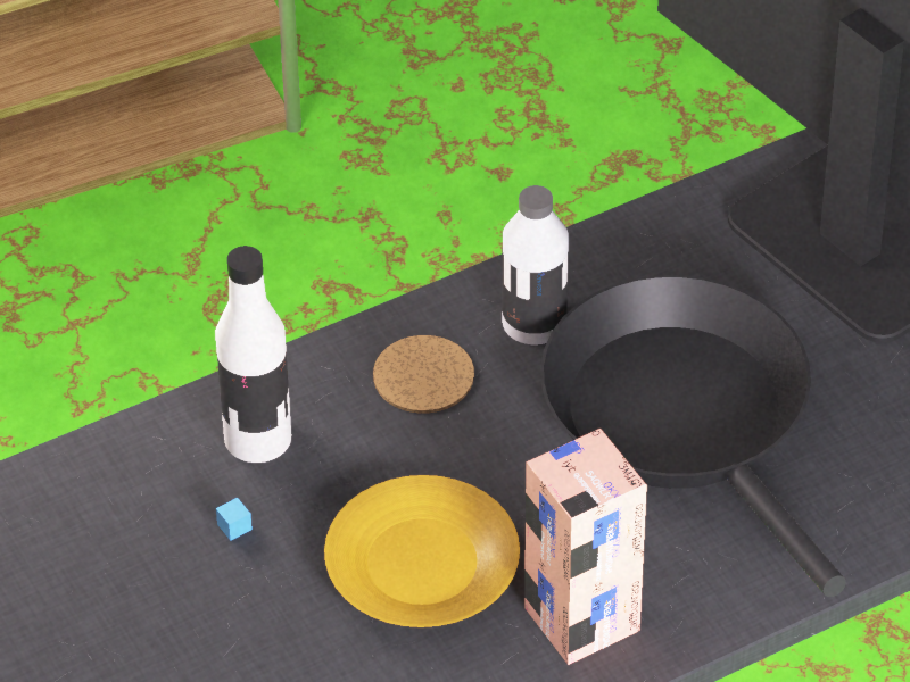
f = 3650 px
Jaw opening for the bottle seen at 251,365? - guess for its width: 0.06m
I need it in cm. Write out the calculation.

Distance from the camera ≈ 314.6 cm
Opposite edges: (218, 356), (286, 351)
Span in the image = √((286 - 218)² + (356 - 351)²) = 68 px
Physical span = distance from the camera × span in the image / focal length = 314.6 × 68 / 3650 = 5.9 cm
